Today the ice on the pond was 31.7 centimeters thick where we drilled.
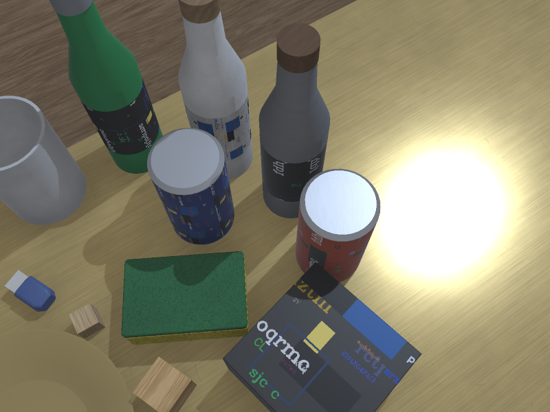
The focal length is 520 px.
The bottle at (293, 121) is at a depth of 40.9 centimeters.
